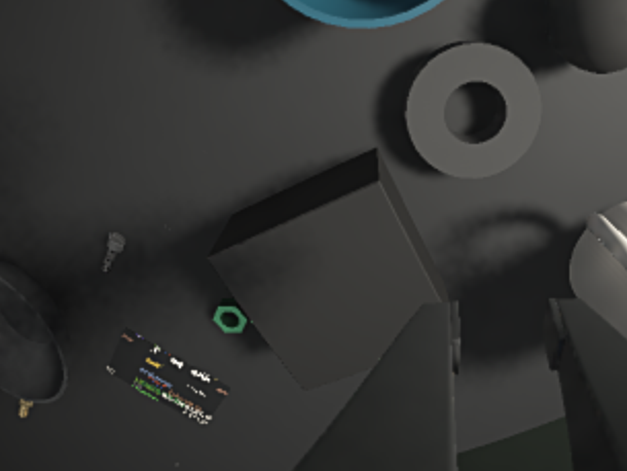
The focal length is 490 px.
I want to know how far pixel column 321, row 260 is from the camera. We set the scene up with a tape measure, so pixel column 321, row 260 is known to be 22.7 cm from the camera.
22.7 cm
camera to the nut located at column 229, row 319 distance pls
Roughly 31.1 cm
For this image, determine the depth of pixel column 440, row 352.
Roughly 10.4 cm
